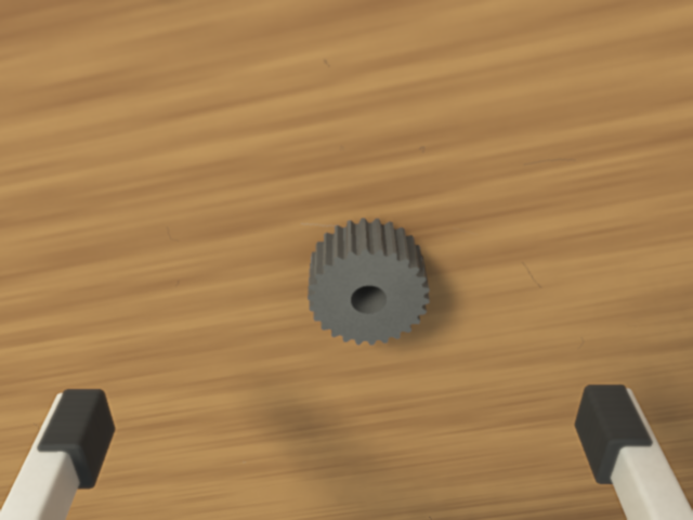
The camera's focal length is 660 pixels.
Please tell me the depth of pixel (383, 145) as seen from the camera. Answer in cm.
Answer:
15.2 centimeters.
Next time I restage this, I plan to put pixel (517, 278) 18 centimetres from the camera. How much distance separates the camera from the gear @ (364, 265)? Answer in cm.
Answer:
15.4 centimeters.
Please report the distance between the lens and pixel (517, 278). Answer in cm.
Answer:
17.4 centimeters.
